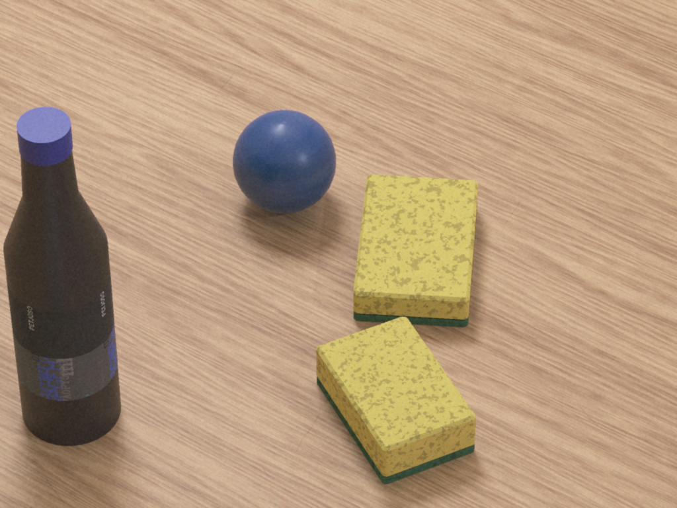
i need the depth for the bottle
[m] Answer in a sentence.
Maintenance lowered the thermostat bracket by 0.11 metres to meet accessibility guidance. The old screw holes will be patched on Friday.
It's roughly 1.67 metres from the lens.
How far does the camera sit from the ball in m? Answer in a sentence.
It's 1.86 metres away.
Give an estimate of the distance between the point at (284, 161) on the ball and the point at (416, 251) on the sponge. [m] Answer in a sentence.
That's roughly 0.1 metres.
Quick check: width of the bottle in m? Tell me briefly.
Looks like 0.06 metres.
